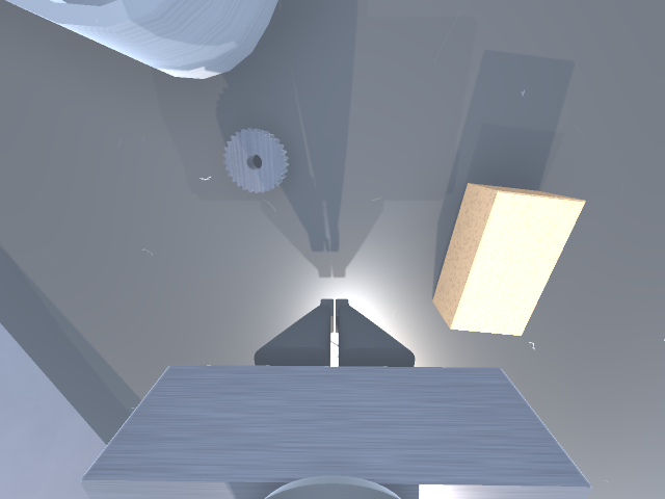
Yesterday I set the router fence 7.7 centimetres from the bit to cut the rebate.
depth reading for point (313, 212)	15.5 centimetres.
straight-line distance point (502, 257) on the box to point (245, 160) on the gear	14.5 centimetres.
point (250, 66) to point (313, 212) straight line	8.1 centimetres.
